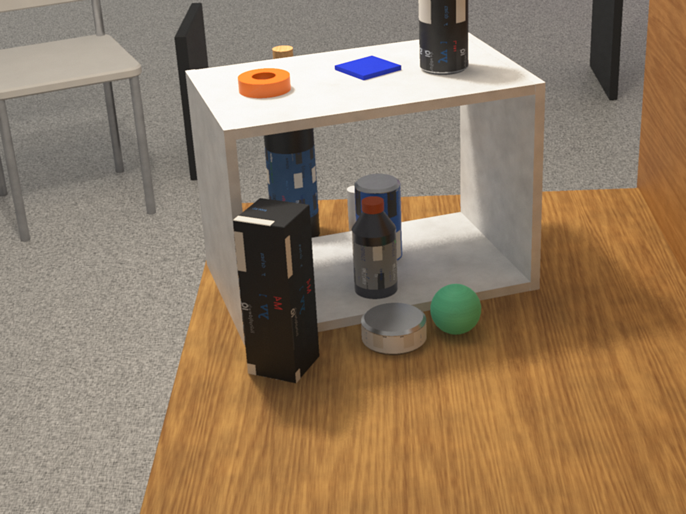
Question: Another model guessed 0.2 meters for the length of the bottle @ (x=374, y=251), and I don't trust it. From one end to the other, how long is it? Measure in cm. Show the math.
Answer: Depth ≈ 161.7 cm
Endpoints: (372, 196), (376, 298)
Size in pixels = √((376 - 372)² + (298 - 196)²) = 102 px
Focal length ≈ 1190 px
Actual size = depth × size in pixels / focal length = 161.7 × 102 / 1190 = 13.9 cm
